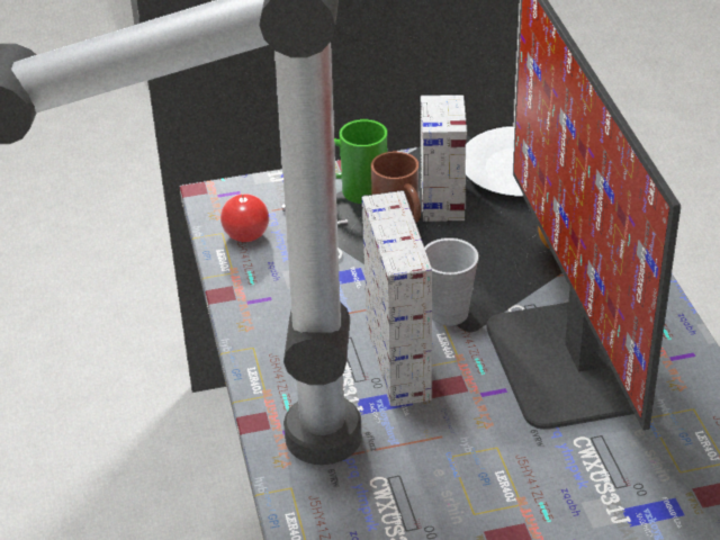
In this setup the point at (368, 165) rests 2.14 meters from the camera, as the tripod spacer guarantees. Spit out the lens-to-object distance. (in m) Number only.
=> 2.14
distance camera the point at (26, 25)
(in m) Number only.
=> 4.14
